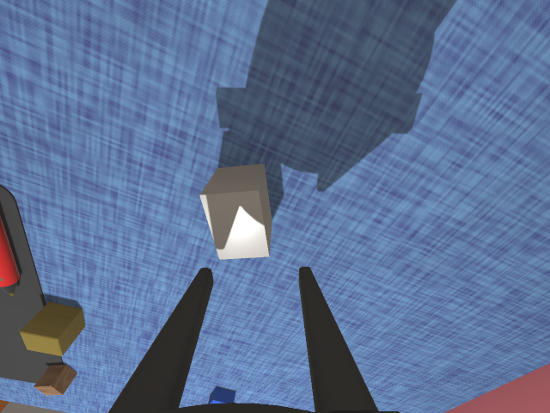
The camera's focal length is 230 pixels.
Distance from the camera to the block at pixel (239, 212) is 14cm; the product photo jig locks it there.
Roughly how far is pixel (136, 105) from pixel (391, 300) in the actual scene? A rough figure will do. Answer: 28cm
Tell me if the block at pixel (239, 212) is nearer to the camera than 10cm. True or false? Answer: false
